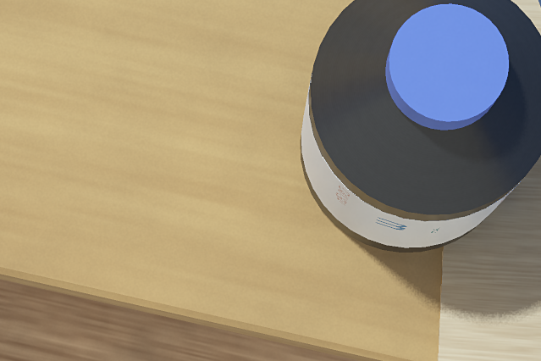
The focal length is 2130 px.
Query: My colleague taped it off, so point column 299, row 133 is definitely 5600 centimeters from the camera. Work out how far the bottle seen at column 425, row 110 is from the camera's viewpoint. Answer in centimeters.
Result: About 53.1 centimeters.
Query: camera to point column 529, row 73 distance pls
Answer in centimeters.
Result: About 56.4 centimeters.
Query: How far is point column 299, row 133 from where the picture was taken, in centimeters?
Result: I think there's been a mix-up: it looks like 67.1 centimeters, not 5600 centimeters.
